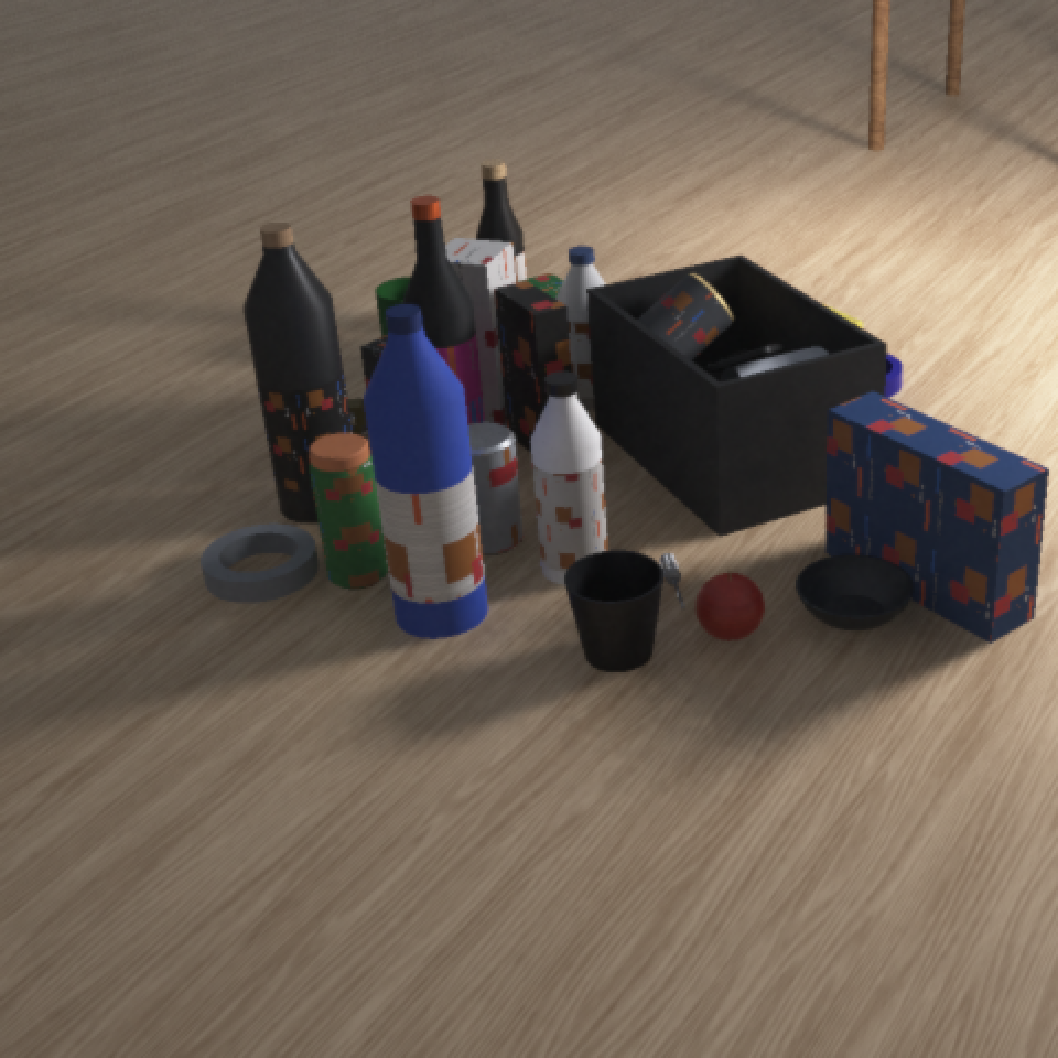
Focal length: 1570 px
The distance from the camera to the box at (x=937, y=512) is 1.44 m.
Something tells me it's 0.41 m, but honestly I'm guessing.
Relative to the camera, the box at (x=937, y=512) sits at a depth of 1.44 m.
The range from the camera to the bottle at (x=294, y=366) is 1.57 m.
